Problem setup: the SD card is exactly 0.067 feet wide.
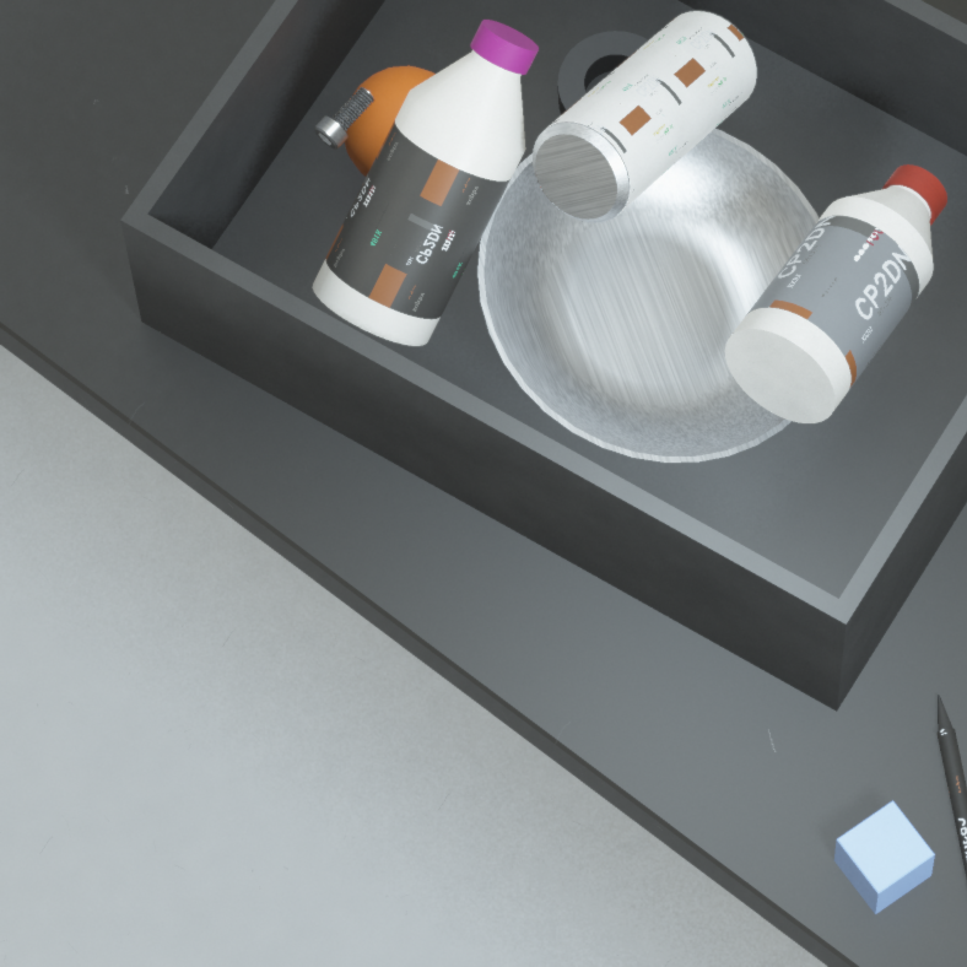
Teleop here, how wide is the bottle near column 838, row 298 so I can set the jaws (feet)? 0.2 feet
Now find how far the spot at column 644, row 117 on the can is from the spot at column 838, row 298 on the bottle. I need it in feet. 0.4 feet
